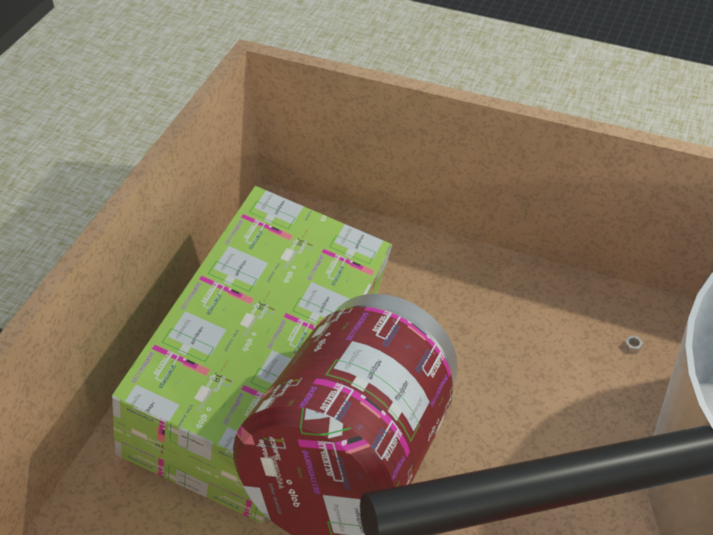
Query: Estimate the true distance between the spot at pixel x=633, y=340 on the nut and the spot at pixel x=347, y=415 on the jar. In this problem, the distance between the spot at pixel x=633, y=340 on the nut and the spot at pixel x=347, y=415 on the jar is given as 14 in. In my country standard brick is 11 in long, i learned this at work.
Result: 14 in
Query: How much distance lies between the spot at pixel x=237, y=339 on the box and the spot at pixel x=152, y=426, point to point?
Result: roughly 3.4 in
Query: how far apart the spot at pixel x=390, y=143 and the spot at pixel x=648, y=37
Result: roughly 75.7 in
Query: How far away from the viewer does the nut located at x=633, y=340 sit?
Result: roughly 33.3 in
